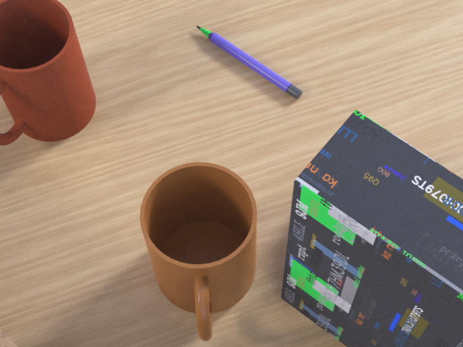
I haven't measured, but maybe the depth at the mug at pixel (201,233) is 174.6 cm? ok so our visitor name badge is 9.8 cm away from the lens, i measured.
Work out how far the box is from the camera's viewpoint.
roughly 45.5 cm
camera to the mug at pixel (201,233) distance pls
roughly 68.7 cm
